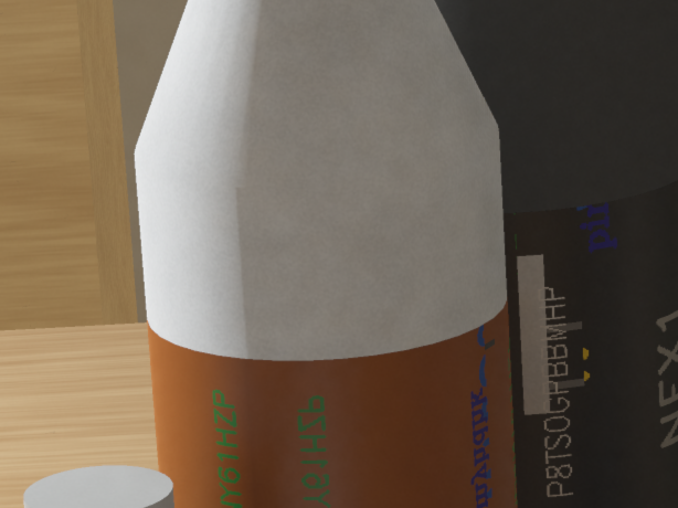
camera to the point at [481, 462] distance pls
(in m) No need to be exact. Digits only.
0.74
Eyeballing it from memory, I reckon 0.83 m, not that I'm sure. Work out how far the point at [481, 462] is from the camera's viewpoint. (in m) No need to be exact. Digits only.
0.74
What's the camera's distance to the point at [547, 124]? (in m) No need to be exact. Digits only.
0.79
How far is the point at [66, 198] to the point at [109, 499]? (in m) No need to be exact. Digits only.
2.1
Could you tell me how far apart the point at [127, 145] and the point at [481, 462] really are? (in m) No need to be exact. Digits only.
3.03
